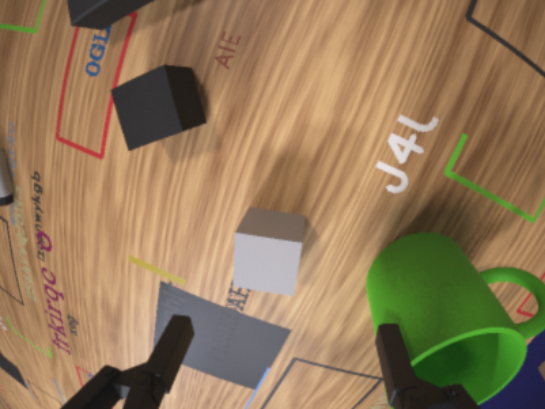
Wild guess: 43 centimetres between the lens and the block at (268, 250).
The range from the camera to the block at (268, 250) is 15 centimetres.
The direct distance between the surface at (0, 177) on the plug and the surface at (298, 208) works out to 26 centimetres.
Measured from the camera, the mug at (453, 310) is 11 centimetres away.
